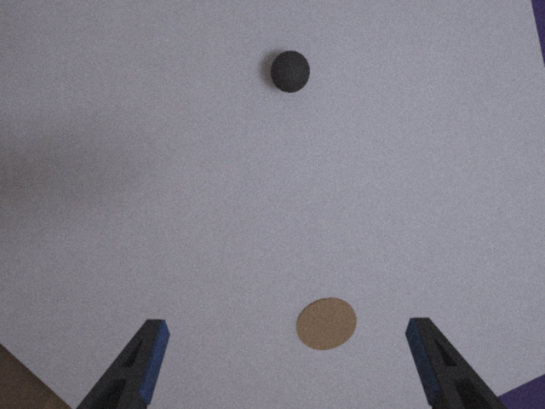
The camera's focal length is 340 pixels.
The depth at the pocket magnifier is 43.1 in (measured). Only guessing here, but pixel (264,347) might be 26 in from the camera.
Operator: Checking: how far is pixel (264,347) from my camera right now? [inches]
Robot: 20.4
